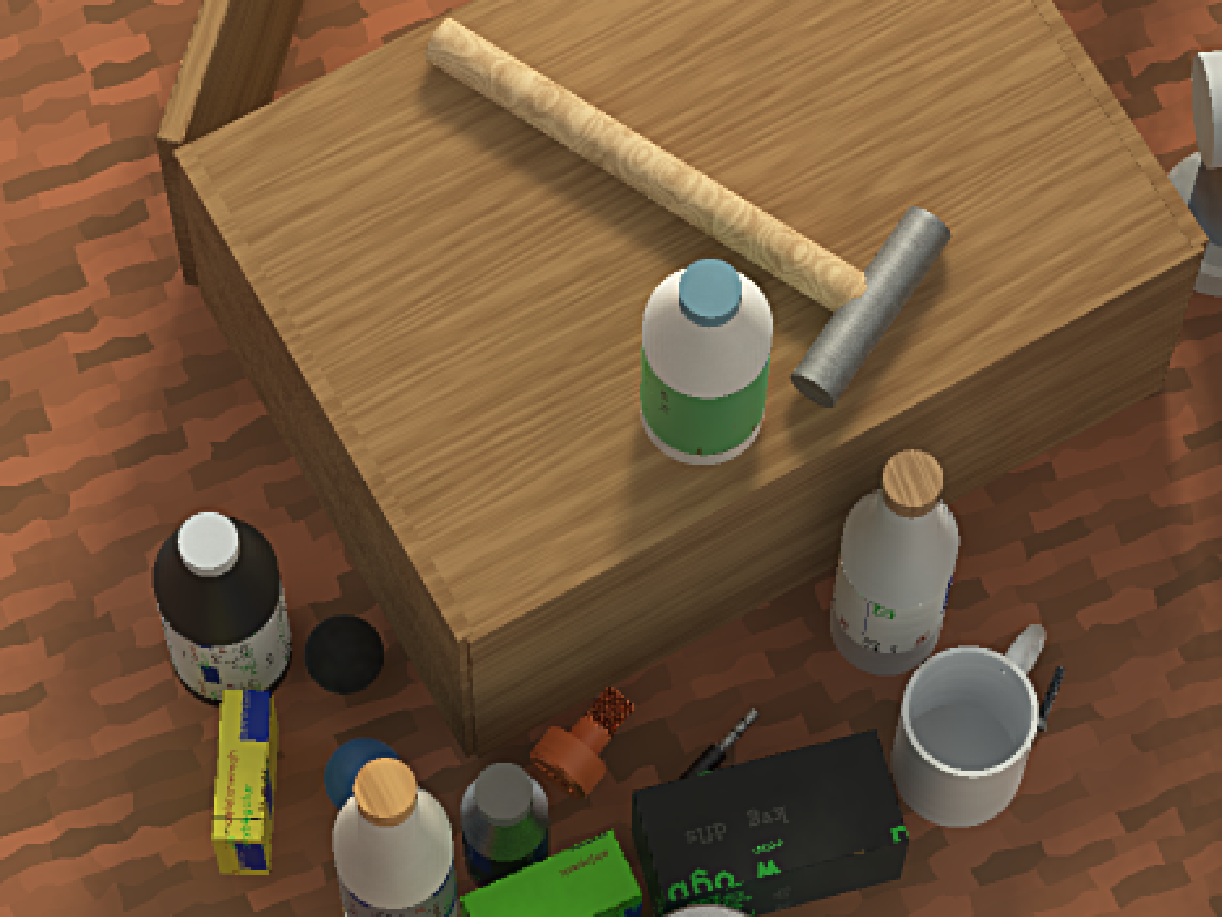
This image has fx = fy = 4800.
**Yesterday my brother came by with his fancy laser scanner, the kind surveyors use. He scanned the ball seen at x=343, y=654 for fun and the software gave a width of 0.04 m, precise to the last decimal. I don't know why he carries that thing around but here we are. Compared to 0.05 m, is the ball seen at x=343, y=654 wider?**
nope

